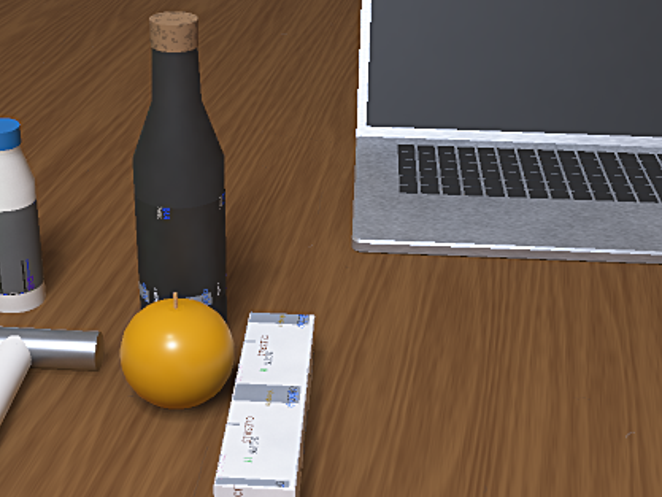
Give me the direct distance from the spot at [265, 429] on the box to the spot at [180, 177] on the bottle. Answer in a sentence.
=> My estimate is 174 millimetres.
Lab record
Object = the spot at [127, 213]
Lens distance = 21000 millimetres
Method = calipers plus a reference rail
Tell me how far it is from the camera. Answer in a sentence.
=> About 1019 millimetres, going by the photo. Is 21000 millimetres a typo?
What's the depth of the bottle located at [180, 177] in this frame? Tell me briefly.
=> 753 millimetres from the camera.
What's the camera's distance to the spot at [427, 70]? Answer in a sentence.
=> The depth is 1160 millimetres.
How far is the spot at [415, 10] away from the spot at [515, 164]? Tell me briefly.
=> Approximately 187 millimetres.
